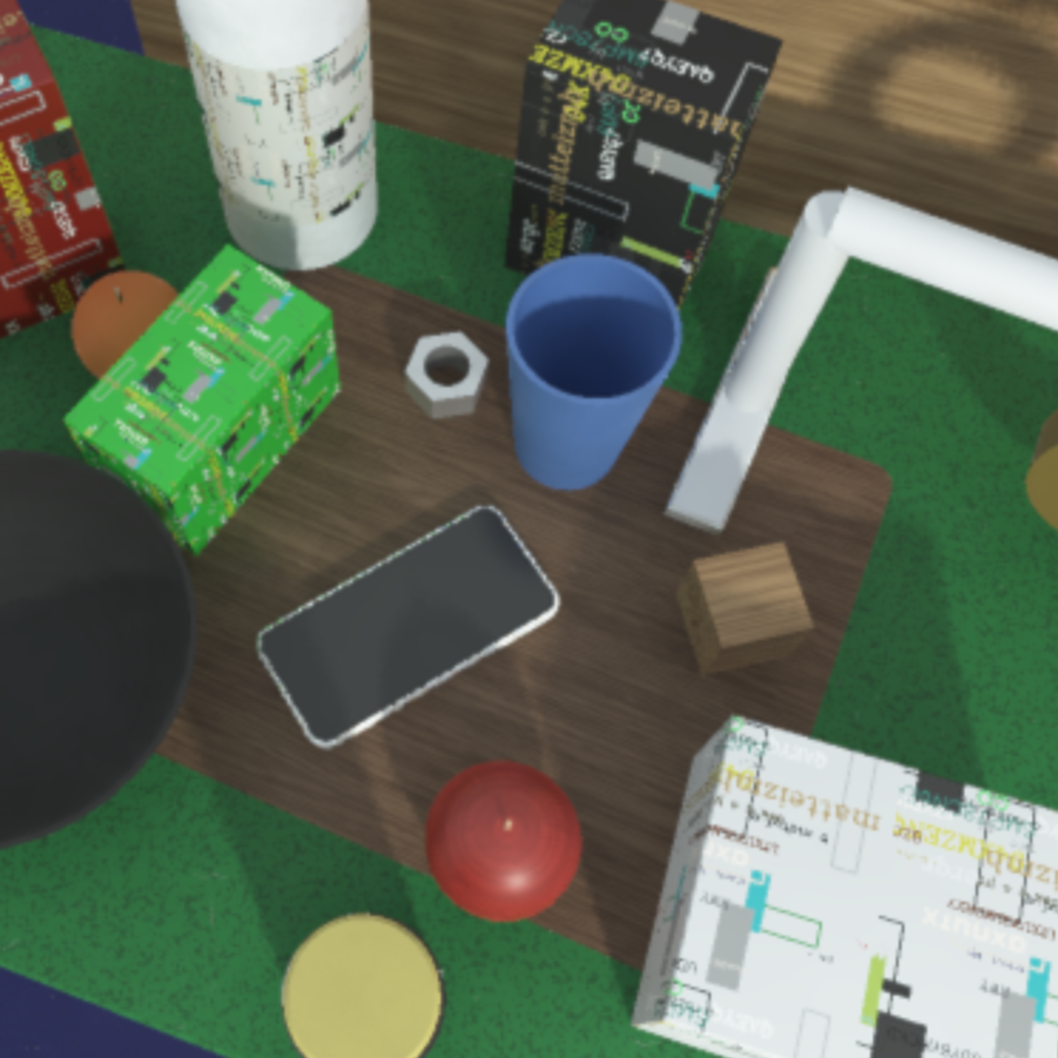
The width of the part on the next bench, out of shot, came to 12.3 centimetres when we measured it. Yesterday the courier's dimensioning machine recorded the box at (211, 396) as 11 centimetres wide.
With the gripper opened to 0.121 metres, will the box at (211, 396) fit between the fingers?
Yes
